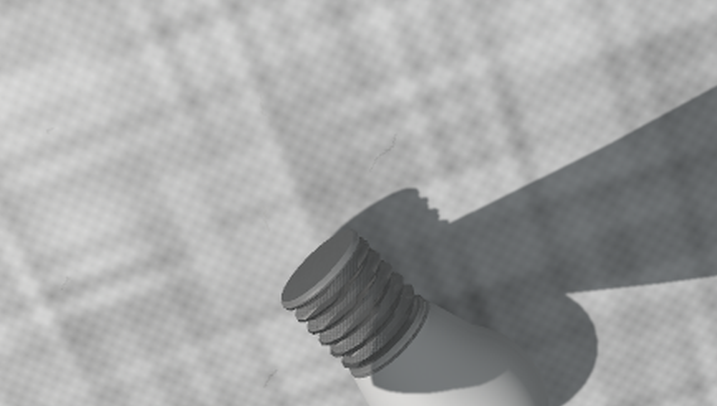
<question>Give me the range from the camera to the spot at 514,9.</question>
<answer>165 millimetres</answer>
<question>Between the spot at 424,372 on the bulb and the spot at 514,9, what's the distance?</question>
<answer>58 millimetres</answer>
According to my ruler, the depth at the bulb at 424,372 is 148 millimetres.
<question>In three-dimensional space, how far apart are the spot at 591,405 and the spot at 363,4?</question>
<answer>76 millimetres</answer>
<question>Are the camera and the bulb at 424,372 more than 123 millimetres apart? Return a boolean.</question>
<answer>True</answer>
